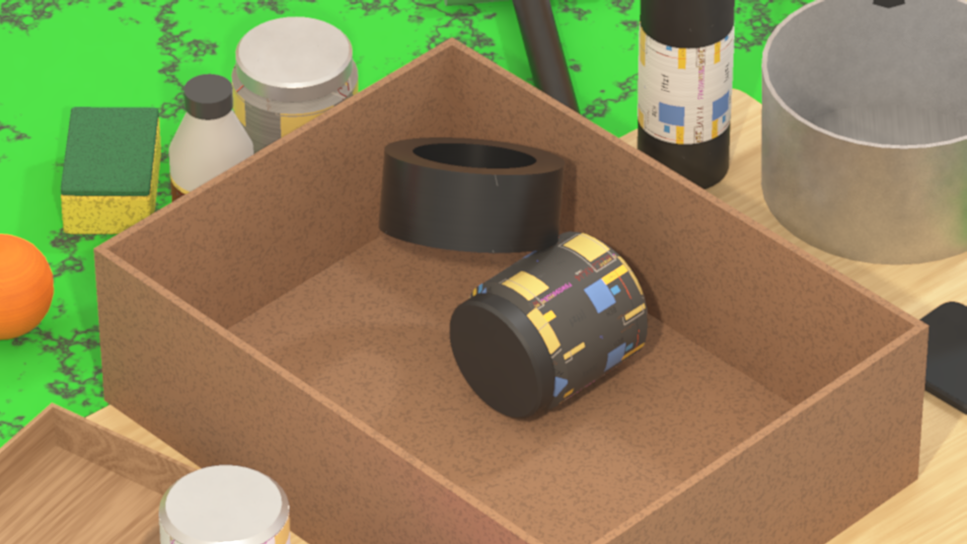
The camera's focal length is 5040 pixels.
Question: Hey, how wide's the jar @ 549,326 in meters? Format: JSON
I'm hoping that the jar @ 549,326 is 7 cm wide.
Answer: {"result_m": 0.09}

